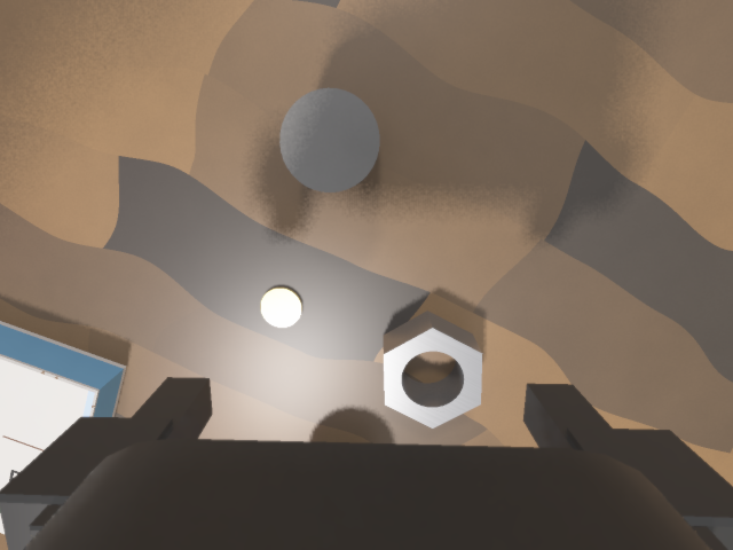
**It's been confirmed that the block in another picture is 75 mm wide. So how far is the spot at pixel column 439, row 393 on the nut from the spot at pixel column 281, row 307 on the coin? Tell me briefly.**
77 mm

